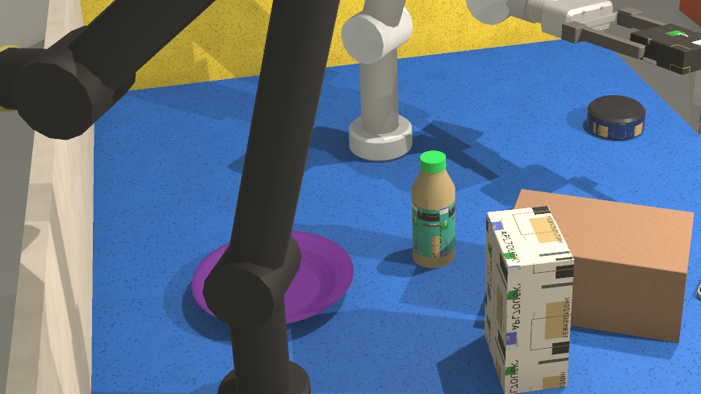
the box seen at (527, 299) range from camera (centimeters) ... 106
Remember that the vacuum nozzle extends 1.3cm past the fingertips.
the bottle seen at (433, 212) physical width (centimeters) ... 4.9
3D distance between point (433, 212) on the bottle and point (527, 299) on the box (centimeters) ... 23.8
